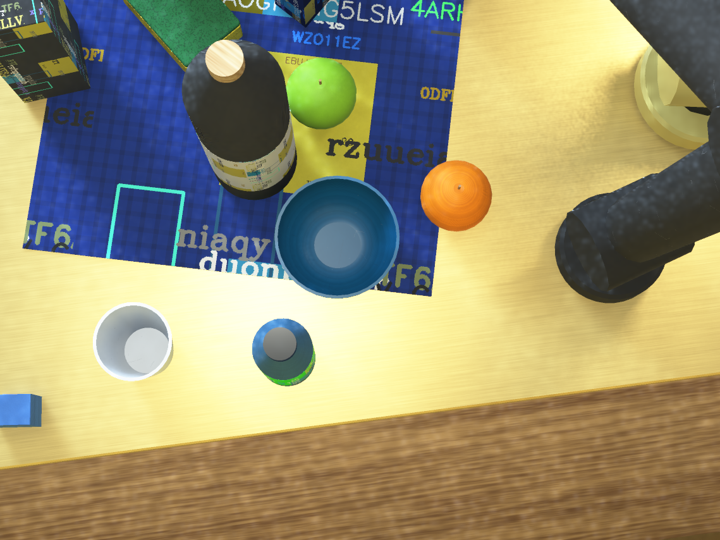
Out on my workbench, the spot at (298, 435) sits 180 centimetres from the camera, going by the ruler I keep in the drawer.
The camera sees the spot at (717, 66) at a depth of 72 centimetres.
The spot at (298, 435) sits 180 centimetres from the camera.
